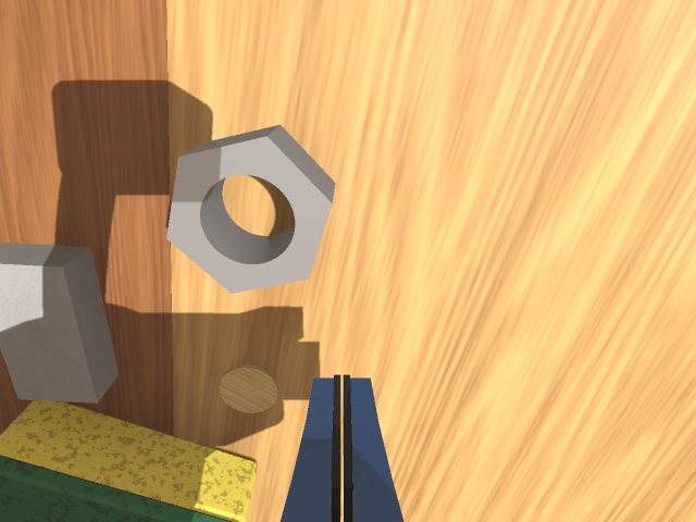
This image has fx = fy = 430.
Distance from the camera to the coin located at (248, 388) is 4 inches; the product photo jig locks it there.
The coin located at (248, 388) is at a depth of 4 inches.
